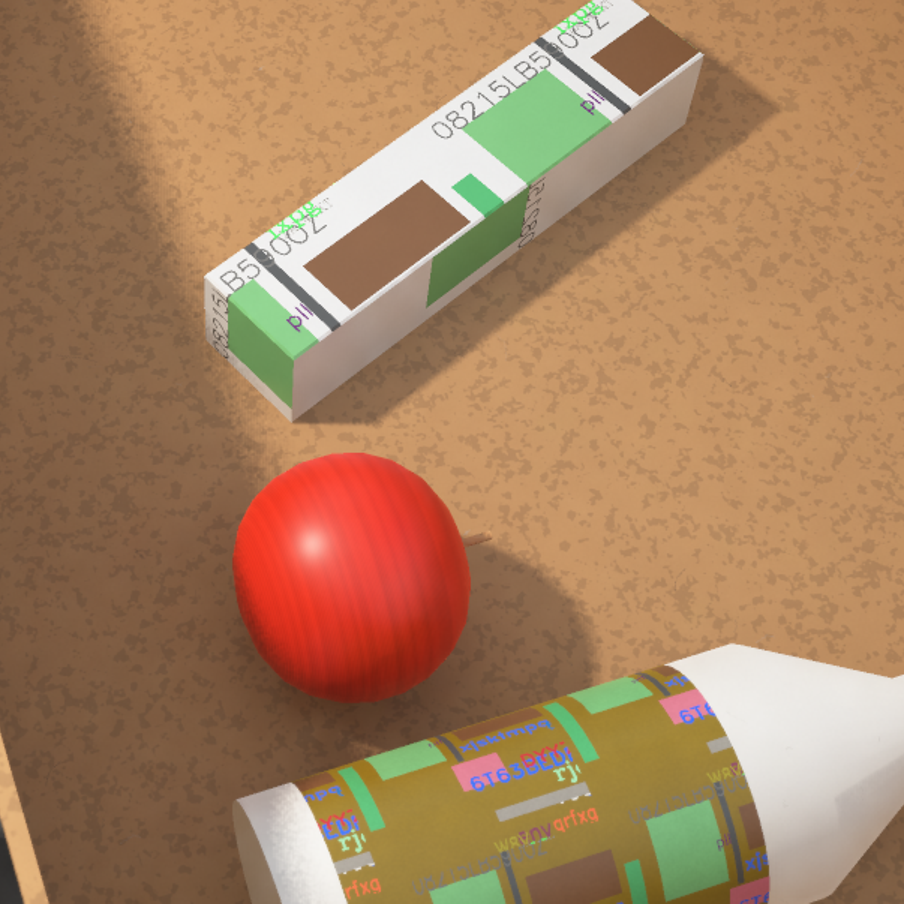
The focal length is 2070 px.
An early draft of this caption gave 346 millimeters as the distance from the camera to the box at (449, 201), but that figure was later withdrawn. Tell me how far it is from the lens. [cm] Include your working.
Real size ≈ 5.3 cm
Endpoints: (406, 134), (503, 262)
Size in the image = √((503 − 406)² + (262 − 134)²) = 161 px
Distance from the camera = focal length × real size / size in the image = 2070 × 5.3 / 161 = 68.1 cm
